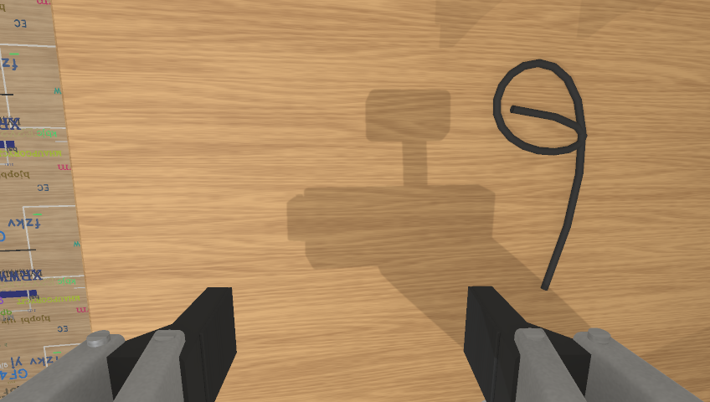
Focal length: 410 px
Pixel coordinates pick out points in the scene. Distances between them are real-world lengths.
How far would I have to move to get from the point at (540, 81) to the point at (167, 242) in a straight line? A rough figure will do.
33 cm
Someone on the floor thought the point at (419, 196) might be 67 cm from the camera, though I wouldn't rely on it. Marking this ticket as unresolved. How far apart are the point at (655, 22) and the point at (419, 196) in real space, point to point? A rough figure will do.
26 cm
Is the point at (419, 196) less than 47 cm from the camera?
yes
